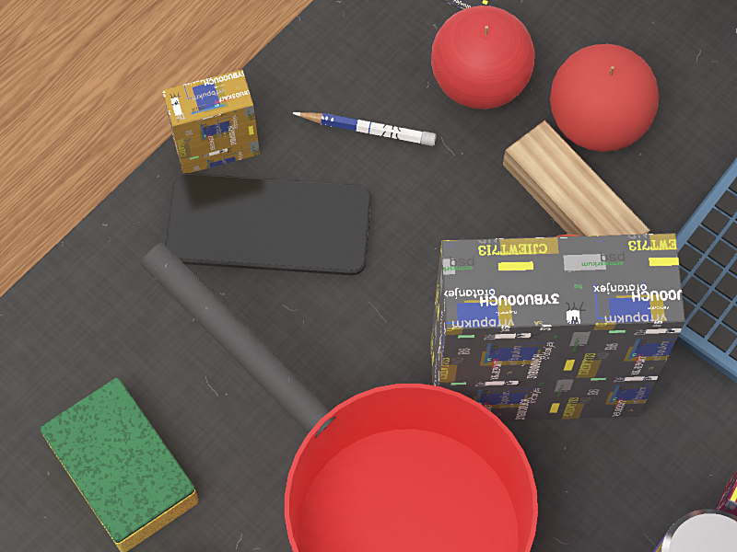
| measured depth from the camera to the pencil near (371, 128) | 54in |
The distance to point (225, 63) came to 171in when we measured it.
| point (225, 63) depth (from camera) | 171in |
